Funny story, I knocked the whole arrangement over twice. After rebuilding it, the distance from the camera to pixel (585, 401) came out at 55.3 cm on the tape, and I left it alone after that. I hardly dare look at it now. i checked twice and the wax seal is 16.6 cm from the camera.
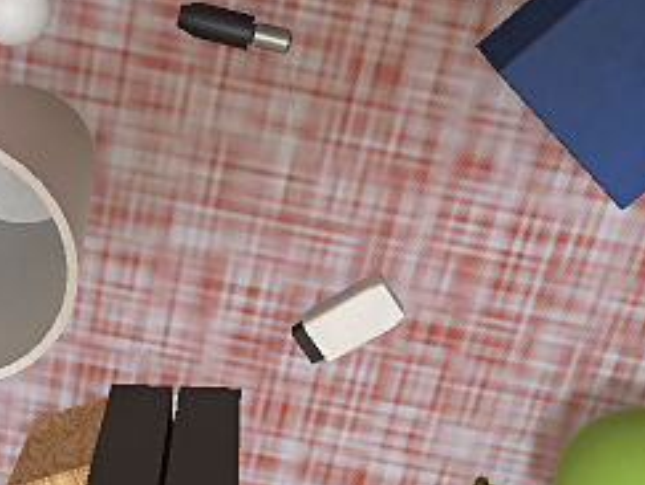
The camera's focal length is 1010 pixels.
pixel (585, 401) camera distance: 55.3 cm.
